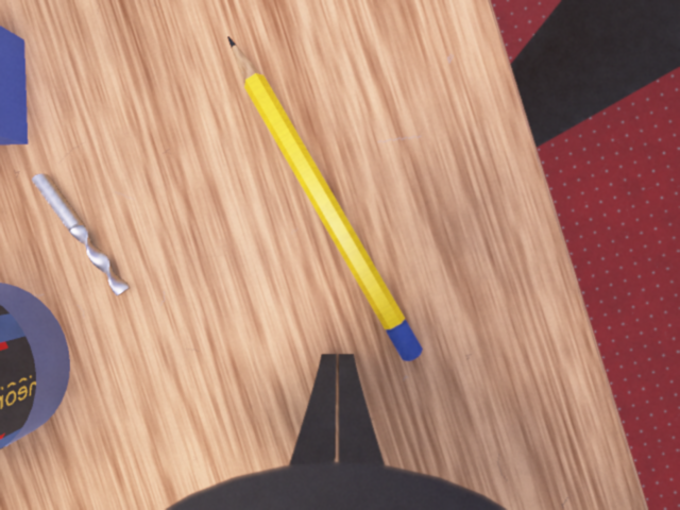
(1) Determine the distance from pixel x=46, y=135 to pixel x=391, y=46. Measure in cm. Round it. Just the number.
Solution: 15
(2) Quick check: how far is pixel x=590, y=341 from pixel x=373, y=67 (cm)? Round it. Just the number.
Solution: 13
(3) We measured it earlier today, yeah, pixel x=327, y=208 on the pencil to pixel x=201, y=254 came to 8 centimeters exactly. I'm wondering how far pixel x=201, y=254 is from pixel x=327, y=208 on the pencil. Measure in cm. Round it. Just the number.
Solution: 8
